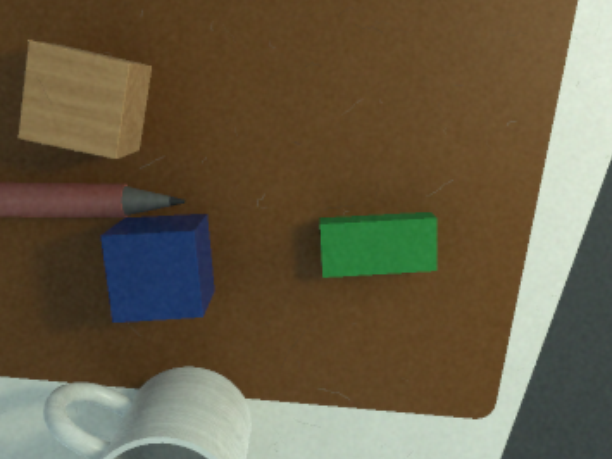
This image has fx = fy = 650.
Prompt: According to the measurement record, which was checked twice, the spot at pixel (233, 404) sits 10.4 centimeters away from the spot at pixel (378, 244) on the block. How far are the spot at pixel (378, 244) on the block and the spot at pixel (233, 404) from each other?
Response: 10.4 centimeters.

